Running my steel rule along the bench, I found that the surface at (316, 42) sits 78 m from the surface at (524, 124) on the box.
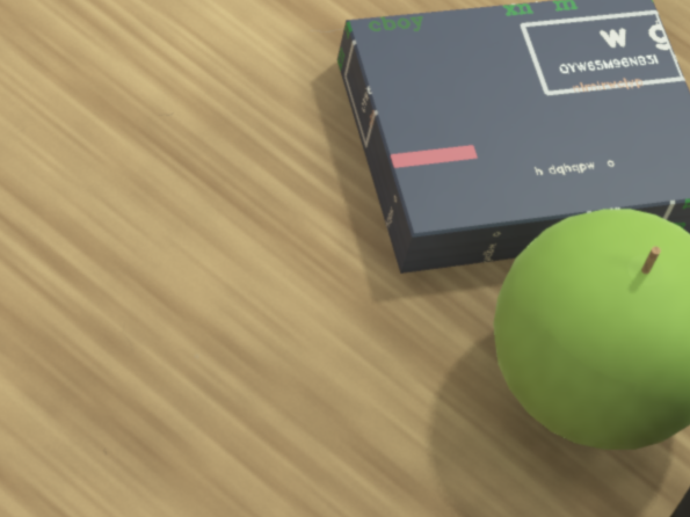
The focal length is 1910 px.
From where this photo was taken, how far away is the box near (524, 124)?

approx. 589 mm

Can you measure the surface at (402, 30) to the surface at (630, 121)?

approx. 77 mm

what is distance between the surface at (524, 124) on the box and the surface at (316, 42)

Roughly 78 mm. The 78 m figure must have the wrong number or unit.

